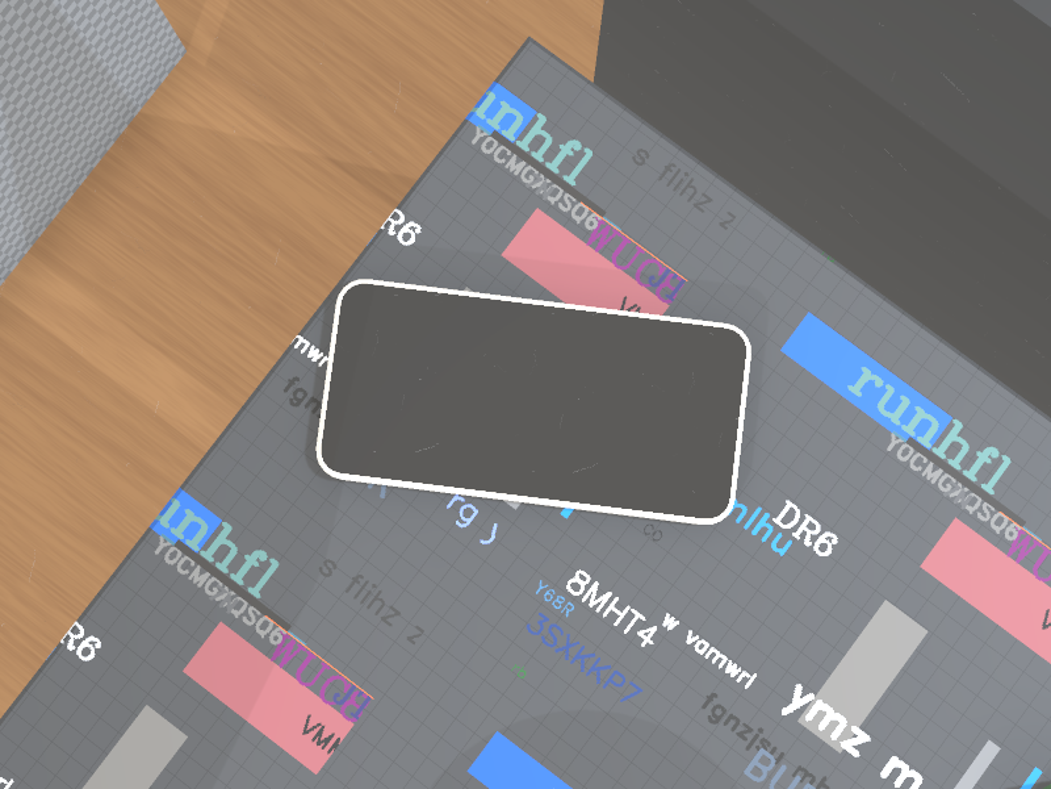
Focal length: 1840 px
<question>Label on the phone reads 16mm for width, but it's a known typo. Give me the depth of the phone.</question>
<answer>about 691mm</answer>
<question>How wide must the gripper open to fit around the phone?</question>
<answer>about 76mm</answer>
